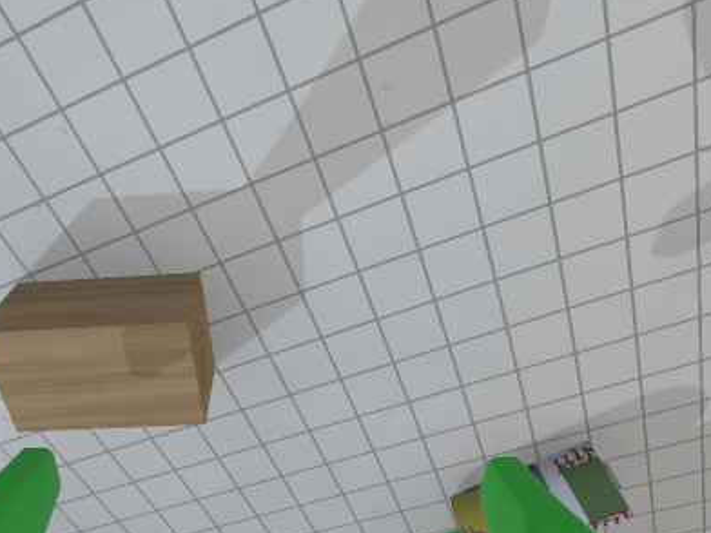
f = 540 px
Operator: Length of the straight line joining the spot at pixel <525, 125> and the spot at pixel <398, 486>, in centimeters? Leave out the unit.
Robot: 13.1
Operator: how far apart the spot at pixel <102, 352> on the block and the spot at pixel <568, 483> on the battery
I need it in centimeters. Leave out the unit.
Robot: 14.8
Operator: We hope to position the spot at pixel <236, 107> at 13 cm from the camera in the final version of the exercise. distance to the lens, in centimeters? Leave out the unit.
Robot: 13.2
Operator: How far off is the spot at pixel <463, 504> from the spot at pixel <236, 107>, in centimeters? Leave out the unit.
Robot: 15
